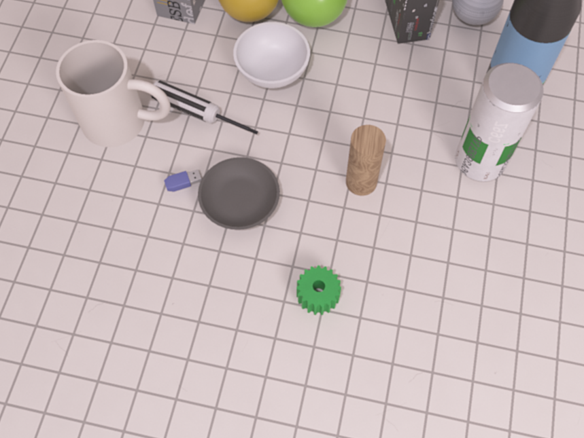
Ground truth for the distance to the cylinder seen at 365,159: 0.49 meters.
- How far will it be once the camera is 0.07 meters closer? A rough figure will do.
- Going by the figure you gave, it's 0.42 meters.
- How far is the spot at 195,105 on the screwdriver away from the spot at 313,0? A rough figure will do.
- I get 0.12 meters.
